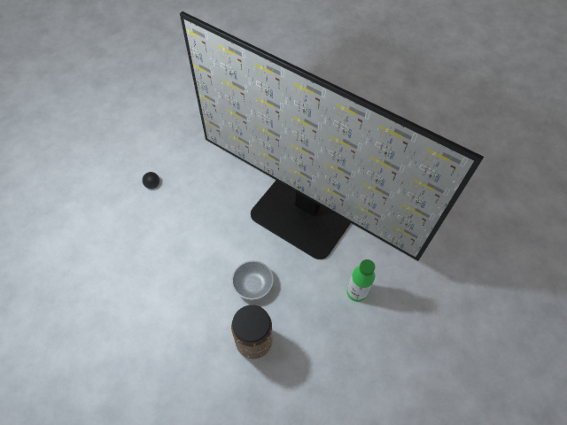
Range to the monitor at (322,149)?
89 centimeters
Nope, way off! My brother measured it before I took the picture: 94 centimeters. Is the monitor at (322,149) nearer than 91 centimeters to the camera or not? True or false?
False
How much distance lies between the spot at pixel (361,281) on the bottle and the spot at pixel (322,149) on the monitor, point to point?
29 centimeters
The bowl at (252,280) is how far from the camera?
111 centimeters
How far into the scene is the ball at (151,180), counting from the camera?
121 centimeters
